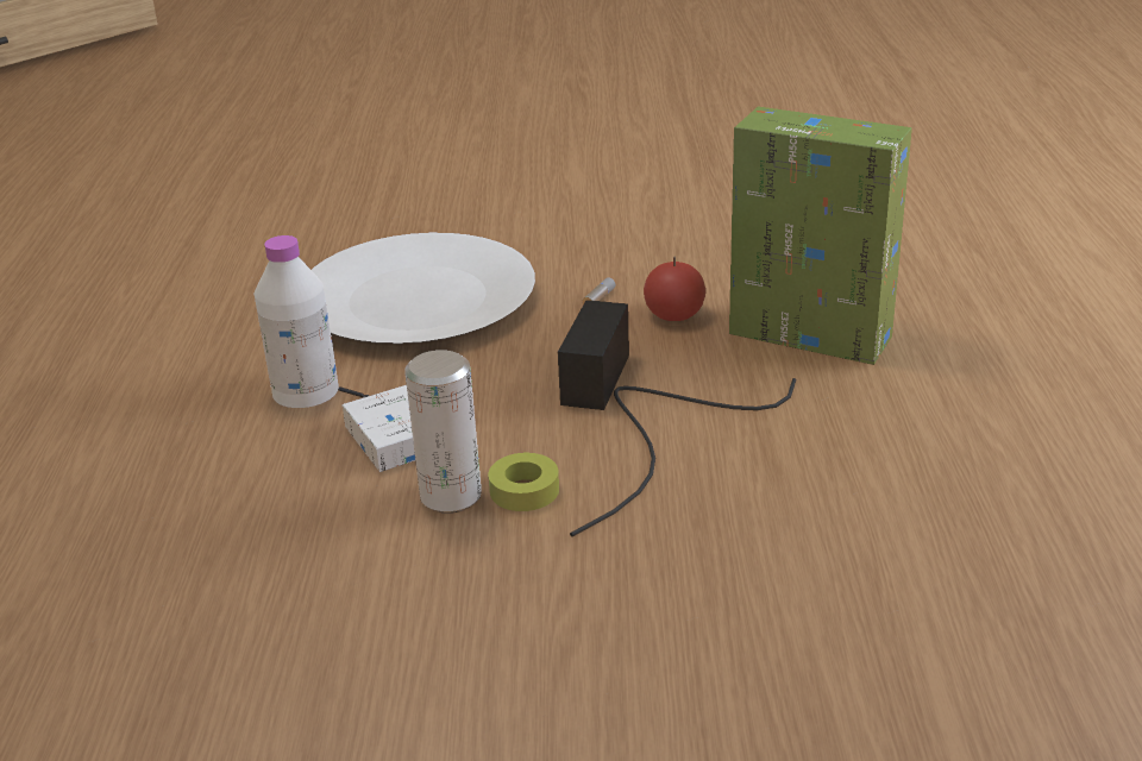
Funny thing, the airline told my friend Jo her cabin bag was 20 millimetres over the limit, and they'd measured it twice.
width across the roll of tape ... 59 millimetres
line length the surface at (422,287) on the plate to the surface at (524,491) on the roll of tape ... 430 millimetres
